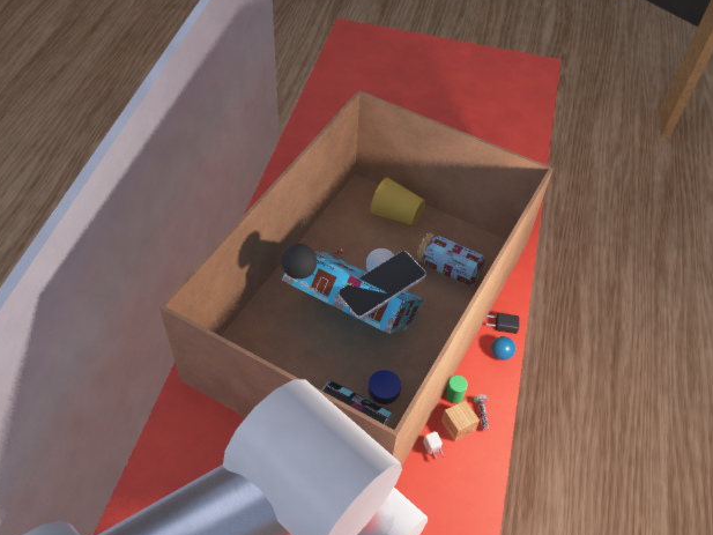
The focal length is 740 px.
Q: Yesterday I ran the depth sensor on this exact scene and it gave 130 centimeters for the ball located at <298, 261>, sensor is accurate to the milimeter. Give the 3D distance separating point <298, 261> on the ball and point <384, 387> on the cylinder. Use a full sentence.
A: Point <298, 261> on the ball and point <384, 387> on the cylinder are 28.5 centimeters apart.
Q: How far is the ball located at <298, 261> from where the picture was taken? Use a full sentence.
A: The ball located at <298, 261> is at a depth of 130 centimeters.
